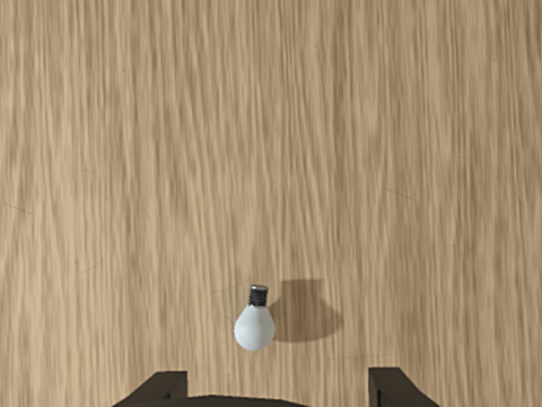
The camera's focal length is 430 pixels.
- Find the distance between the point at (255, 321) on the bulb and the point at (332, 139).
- 12.4 centimetres
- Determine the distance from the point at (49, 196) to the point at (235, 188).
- 11.8 centimetres
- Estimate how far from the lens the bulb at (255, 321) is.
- 25.8 centimetres
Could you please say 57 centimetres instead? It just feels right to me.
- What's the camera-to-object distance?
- 25.8 centimetres
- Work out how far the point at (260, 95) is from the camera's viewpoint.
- 28.4 centimetres
